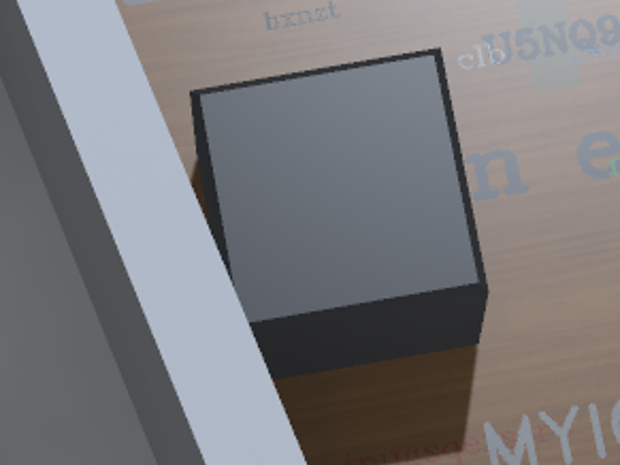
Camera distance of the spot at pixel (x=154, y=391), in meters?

0.54

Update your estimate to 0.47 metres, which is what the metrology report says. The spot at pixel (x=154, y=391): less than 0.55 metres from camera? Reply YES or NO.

YES

